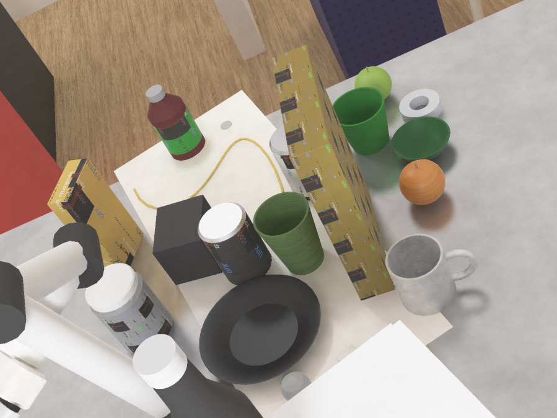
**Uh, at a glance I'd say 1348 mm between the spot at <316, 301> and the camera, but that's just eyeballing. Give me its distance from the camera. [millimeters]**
About 1163 mm.

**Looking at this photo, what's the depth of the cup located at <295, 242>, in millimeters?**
Maybe 1171 mm.

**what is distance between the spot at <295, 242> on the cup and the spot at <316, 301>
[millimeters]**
Around 85 mm.

